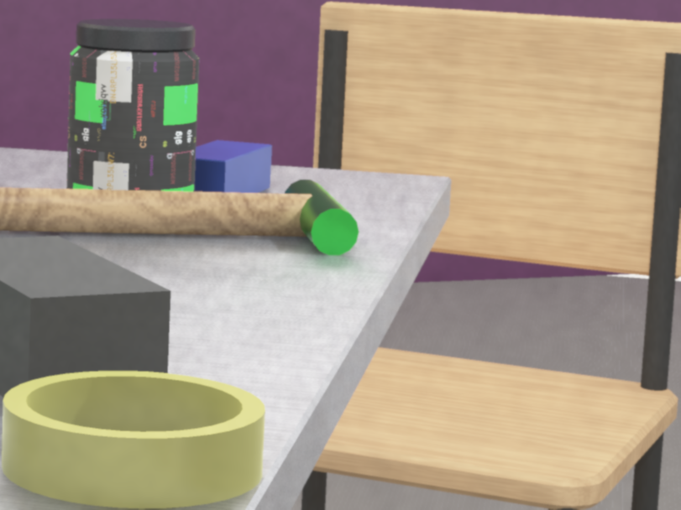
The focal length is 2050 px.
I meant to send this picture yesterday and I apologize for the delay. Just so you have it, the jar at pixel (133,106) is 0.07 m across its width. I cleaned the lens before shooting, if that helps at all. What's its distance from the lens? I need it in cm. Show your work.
Actual span = 7.0 cm (your figure)
Endpoints: (68, 103), (196, 106)
Apparent span = √((196 - 68)² + (106 - 103)²) = 128 px
Distance from the camera = focal length × actual span / apparent span = 2050 × 7.0 / 128 = 112.1 cm
